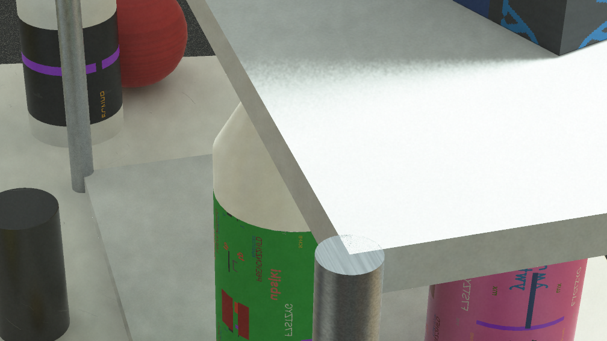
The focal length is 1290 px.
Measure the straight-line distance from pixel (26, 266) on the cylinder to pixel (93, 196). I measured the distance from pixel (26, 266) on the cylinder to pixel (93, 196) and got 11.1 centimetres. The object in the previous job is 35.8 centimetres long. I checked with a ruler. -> Straight line: 11.1 centimetres.
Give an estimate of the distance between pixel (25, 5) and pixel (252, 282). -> It comes to 26.5 centimetres.
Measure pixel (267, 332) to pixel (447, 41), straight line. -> I get 21.2 centimetres.
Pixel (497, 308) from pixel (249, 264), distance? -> 9.1 centimetres
